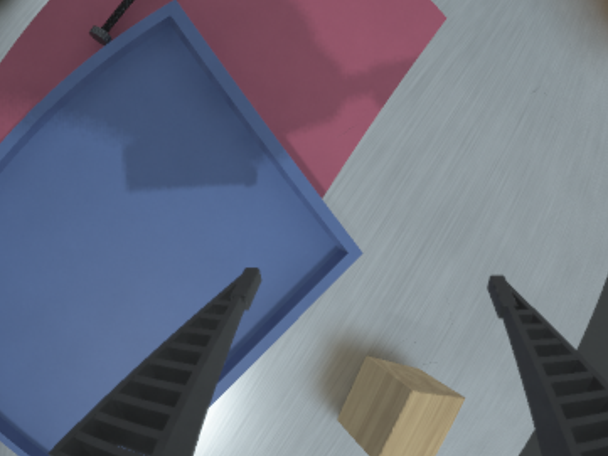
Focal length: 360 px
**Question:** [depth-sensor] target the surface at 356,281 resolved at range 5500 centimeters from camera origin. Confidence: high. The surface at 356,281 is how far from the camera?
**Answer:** 5500 centimeters can't be right. It looks like about 23.8 centimeters.

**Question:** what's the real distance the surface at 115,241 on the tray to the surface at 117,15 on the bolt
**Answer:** 12.2 centimeters

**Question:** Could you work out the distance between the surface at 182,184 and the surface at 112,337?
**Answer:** 9.6 centimeters

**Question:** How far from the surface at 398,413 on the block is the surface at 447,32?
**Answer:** 28.3 centimeters

